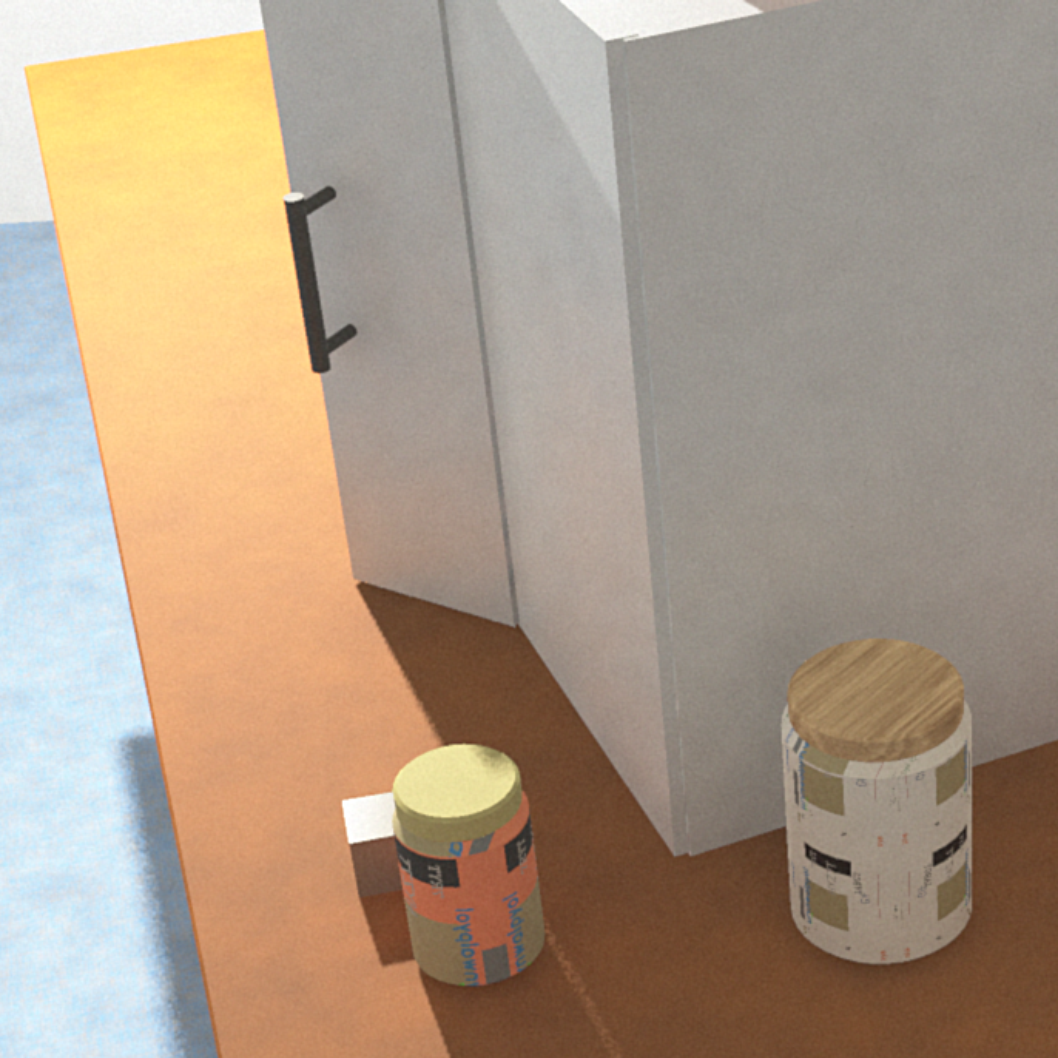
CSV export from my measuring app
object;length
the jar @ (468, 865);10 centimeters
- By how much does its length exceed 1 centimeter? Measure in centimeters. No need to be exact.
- 9 centimeters
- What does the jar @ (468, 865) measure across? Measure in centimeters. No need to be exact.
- approx. 5 centimeters
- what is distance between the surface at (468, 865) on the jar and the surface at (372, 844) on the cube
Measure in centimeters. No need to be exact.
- approx. 9 centimeters
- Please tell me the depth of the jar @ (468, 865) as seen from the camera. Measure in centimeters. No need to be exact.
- approx. 103 centimeters
